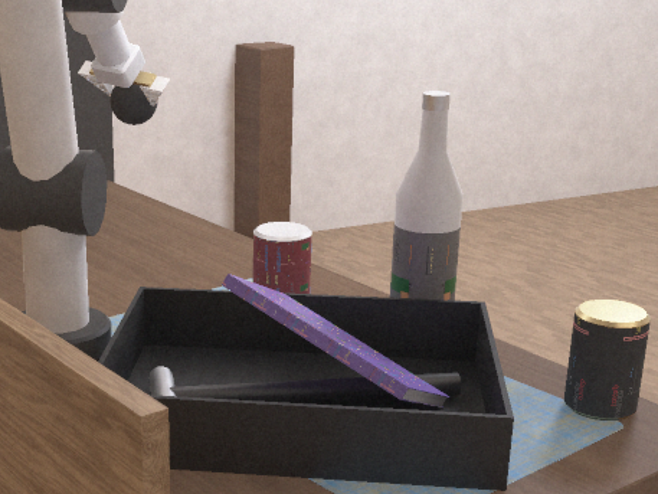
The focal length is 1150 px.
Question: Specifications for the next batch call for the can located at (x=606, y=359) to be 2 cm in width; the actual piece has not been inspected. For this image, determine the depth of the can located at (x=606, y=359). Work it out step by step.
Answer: Real size ~ 7.3 cm
Edge pixels: (568, 354), (642, 365)
Size in the image = sqrt((642 - 568)**2 + (365 - 354)**2) = 75 px
Depth = focal length * real size / size in the image = 1150 * 7.3 / 75 = 111.9 cm
